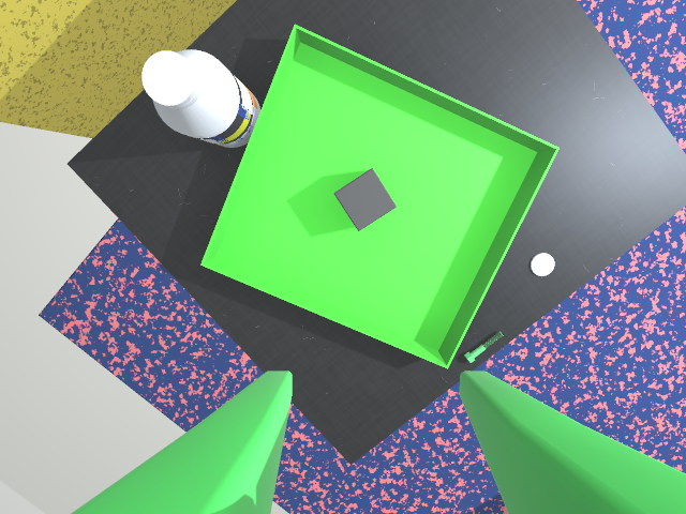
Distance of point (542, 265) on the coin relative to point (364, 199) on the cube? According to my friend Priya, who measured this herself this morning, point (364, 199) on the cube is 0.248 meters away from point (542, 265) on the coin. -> 0.248 meters.
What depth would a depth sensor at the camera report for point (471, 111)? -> 0.483 meters.
